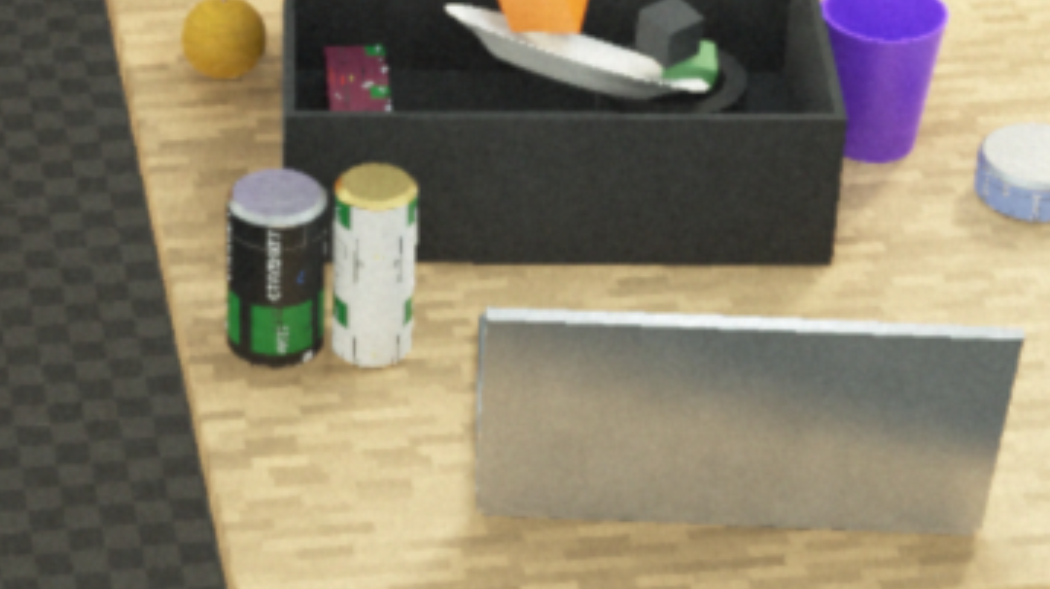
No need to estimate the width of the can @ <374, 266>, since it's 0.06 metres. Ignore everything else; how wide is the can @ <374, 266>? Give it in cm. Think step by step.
Physical span = 6.0 cm (from the question)
No estimate is needed, so the answer is 6.0 cm.
